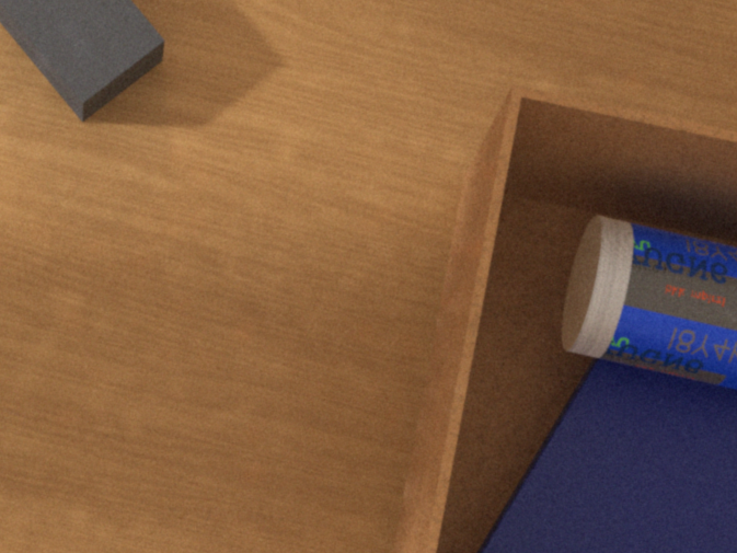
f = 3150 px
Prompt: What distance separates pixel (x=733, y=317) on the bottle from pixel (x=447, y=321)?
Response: about 0.13 m

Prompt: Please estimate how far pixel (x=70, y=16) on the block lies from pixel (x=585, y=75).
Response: about 0.26 m

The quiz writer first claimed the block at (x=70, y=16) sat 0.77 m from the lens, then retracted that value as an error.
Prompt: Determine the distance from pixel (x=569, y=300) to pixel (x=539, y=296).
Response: about 0.06 m

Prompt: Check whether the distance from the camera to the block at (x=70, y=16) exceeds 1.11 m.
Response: yes

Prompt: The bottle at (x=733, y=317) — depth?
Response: about 1.43 m

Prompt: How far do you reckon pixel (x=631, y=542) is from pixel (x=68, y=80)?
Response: about 0.34 m

